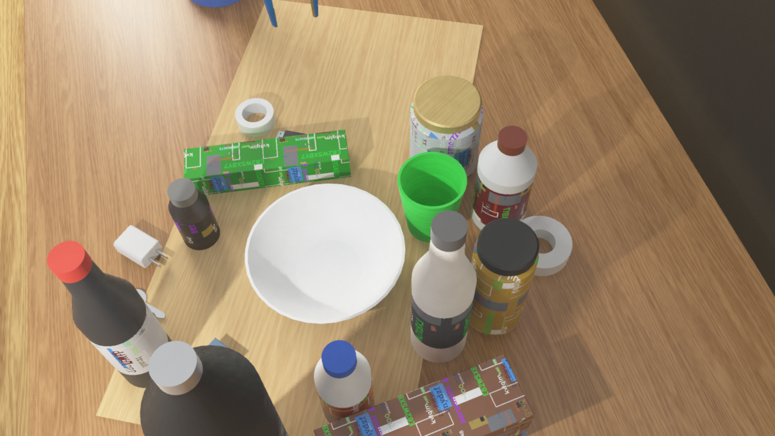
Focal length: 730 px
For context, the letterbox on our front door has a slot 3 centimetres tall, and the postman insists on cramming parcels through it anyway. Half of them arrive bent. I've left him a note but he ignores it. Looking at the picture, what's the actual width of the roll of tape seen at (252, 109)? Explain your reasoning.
Distance from the camera: about 93.9 cm
Endpoints: (237, 123), (273, 112)
Apparent size = sqrt((273 - 237)^2 + (123 - 112)^2) = 38 px
Real size = distance from the camera * apparent size / focal length = 93.9 * 38 / 730 = 4.9 cm
